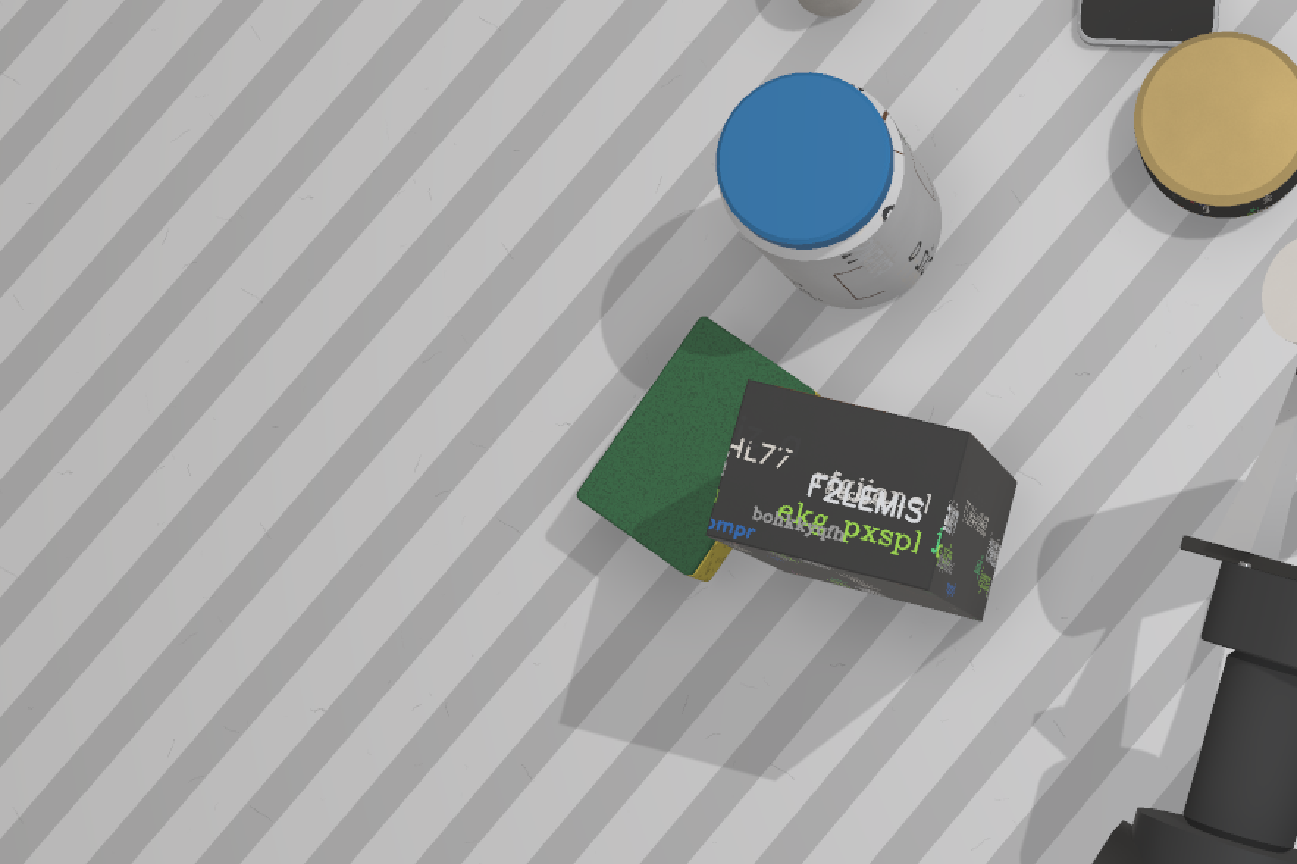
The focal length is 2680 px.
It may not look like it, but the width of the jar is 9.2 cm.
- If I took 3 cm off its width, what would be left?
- 6.2 cm.
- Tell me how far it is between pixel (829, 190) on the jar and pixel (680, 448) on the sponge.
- Approx. 18.3 cm.
